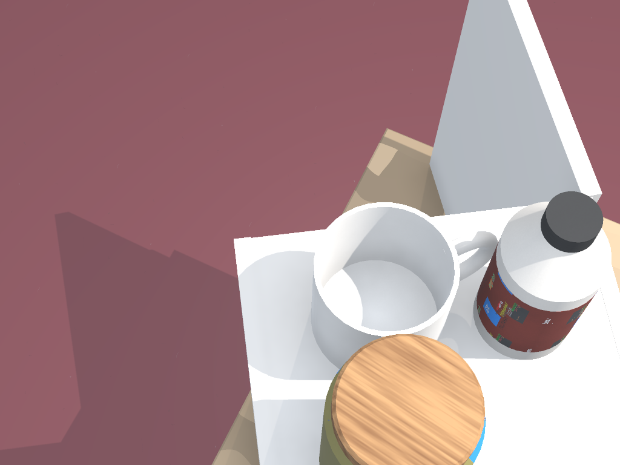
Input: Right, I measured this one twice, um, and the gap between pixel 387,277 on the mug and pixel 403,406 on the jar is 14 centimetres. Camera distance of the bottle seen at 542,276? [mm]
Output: Depth: 459 millimetres.
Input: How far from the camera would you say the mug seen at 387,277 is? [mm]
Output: The depth is 550 millimetres.
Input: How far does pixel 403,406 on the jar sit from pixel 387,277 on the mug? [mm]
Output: 140 millimetres
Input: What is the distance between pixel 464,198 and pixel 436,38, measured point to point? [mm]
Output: It comes to 870 millimetres.
